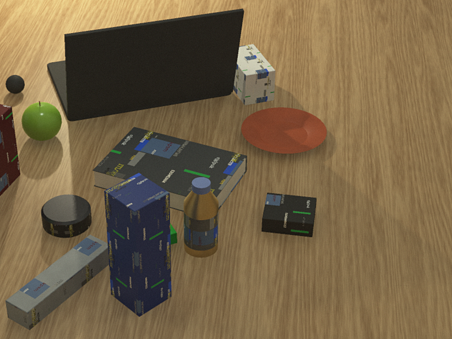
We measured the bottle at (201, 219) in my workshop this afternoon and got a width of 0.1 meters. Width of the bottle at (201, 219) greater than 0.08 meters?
Yep
